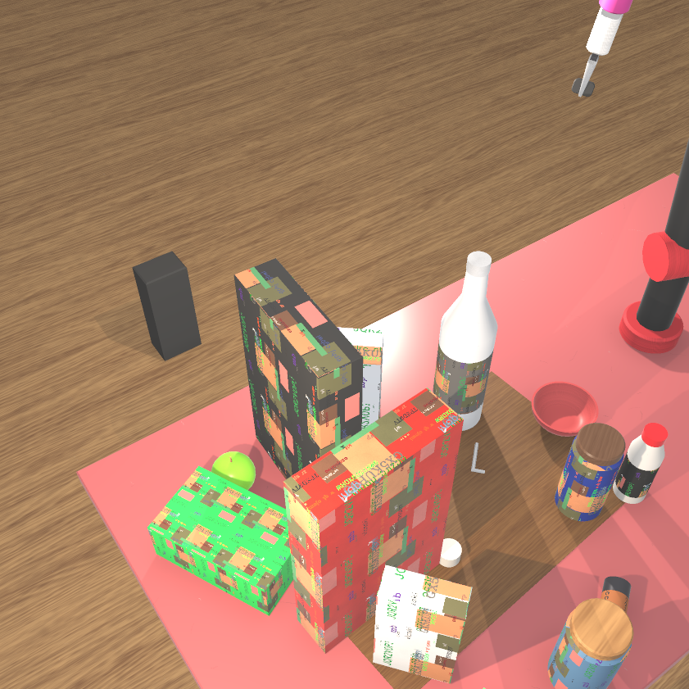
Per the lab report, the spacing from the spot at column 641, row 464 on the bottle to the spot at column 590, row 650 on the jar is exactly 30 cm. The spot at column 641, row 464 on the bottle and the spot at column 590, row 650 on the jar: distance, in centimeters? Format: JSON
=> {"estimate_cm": 30}
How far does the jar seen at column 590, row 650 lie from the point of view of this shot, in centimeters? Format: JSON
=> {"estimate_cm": 84.9}
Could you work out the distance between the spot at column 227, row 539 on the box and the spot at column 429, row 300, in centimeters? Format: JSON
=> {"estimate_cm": 58.8}
